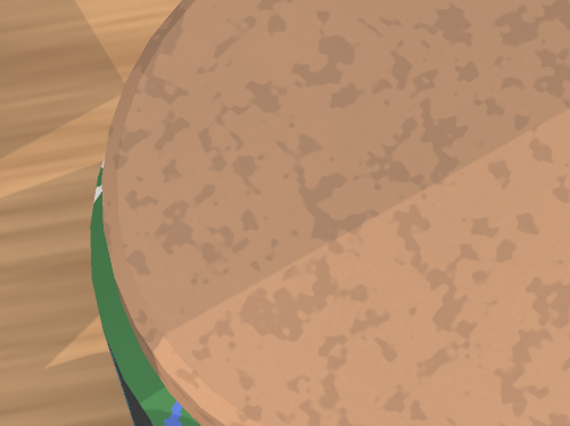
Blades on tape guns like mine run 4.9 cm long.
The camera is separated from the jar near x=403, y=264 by 25.9 cm.
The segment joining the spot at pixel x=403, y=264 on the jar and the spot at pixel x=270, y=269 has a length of 1.6 cm.
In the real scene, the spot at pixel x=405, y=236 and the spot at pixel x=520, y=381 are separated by 2.2 cm, point to point.
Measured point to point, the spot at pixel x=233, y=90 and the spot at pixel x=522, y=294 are 4.3 cm apart.
